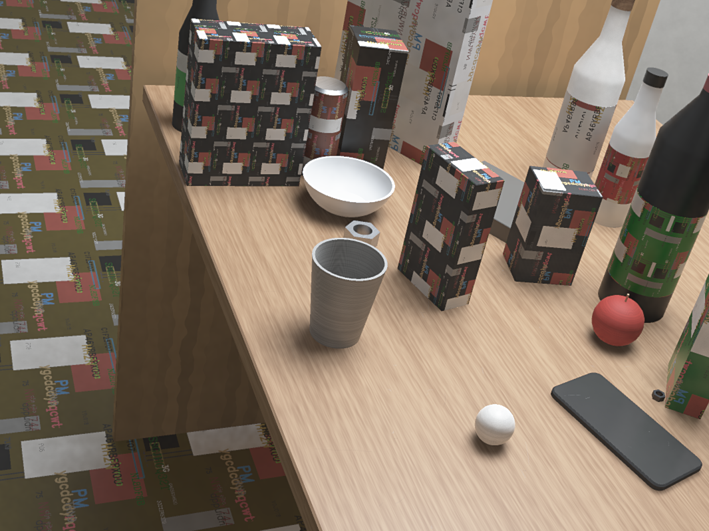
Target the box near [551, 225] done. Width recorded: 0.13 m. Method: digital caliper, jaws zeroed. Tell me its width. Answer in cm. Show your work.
True size: about 13.0 cm (your figure)
There's nothing to calculate: the width is 13.0 cm.
